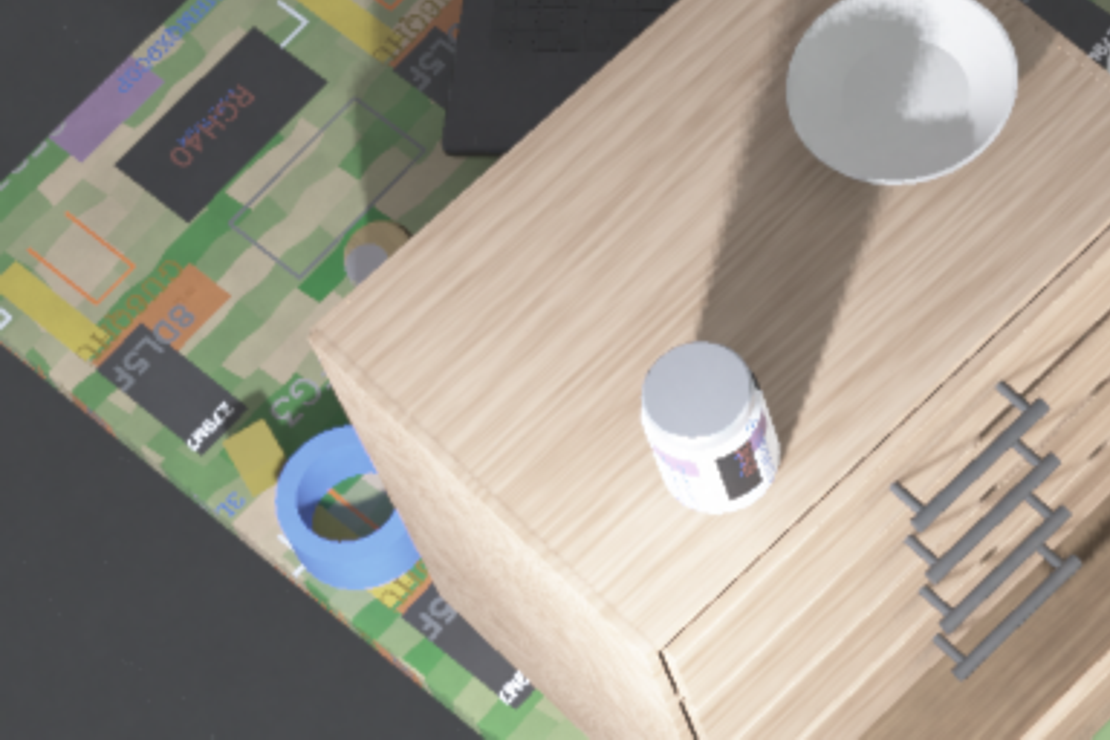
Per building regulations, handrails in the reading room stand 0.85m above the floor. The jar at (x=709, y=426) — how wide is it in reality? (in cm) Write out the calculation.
Depth ≈ 268.9 cm
Opposite edges: (651, 446), (764, 408)
Apparent size = √((764 − 651)² + (446 − 408)²) = 119 px
Focal length ≈ 4500 px
True size = depth × apparent size / focal length = 268.9 × 119 / 4500 = 7.1 cm
